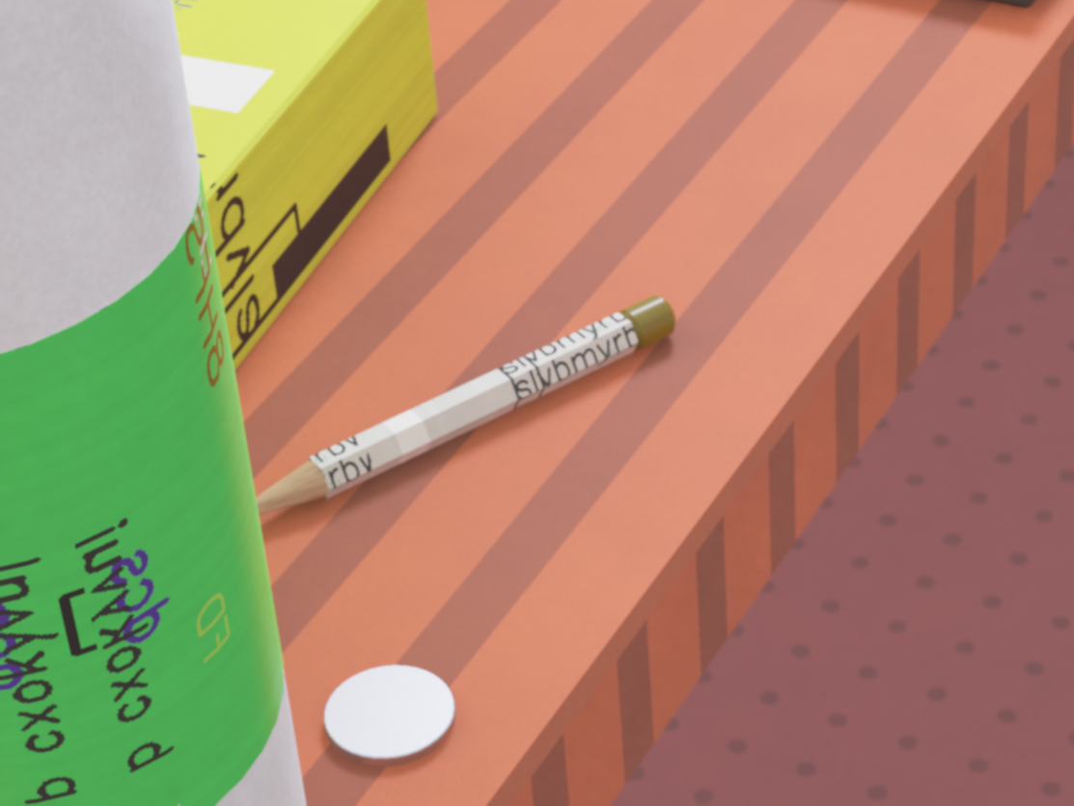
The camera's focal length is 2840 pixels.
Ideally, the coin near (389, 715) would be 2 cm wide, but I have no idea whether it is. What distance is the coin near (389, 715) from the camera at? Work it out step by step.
Real size ≈ 1.9 cm
Opposite edges: (324, 716), (454, 716)
Apparent size = 454 − 324 = 130 px
Depth = focal length × real size / apparent size = 2840 × 1.9 / 130 = 41.5 cm
